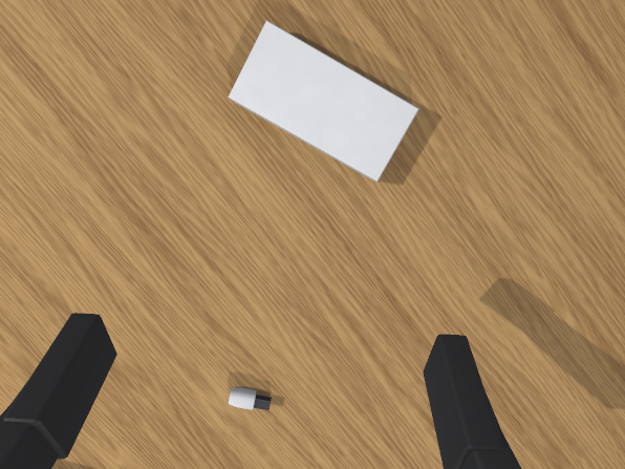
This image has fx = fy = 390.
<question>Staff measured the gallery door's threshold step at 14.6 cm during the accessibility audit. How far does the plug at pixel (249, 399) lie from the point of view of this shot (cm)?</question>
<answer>30</answer>
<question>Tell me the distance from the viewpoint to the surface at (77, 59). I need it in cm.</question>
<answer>27.5</answer>
